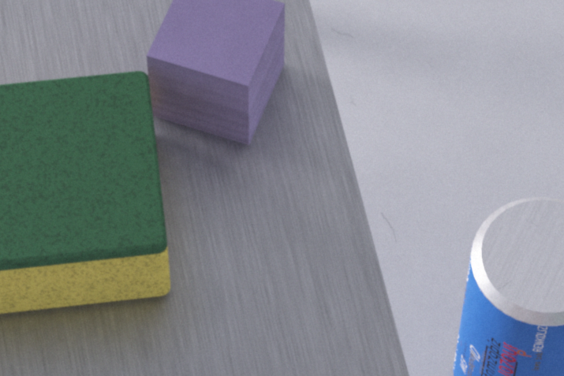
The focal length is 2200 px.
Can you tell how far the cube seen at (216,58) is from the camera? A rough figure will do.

Around 73 cm.

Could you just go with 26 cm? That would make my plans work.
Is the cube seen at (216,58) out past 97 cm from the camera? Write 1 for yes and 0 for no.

0

